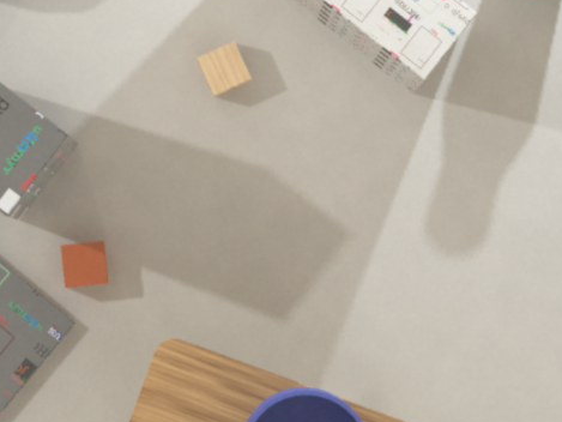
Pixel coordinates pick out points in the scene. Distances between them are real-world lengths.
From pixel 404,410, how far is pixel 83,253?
0.3 m.
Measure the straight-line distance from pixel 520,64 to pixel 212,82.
0.2 m.
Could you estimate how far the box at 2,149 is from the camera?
3.3 m.
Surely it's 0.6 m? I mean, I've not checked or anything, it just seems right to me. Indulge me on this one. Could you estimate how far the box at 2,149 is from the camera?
3.3 m.
